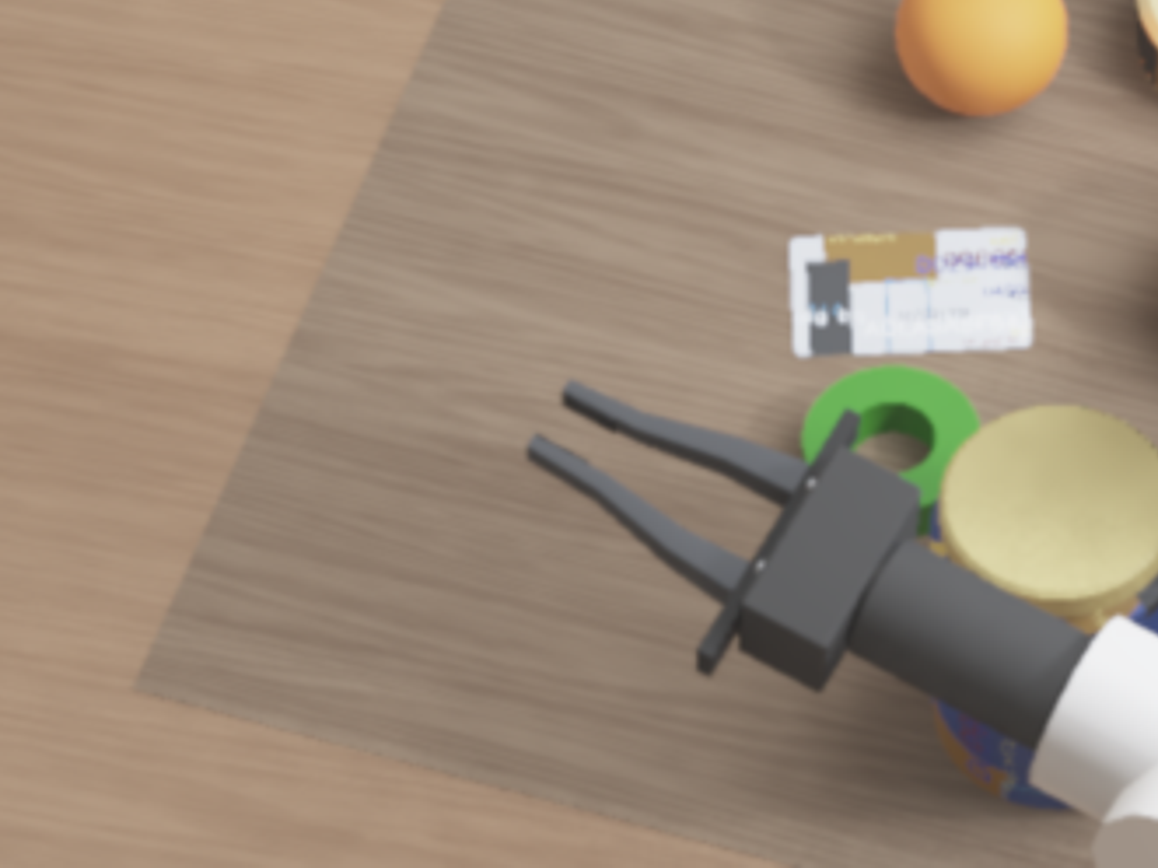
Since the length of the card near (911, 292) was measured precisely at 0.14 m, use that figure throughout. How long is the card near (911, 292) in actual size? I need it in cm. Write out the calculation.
Physical size ≈ 14.0 cm (as stated)
Answer: 14.0 cm
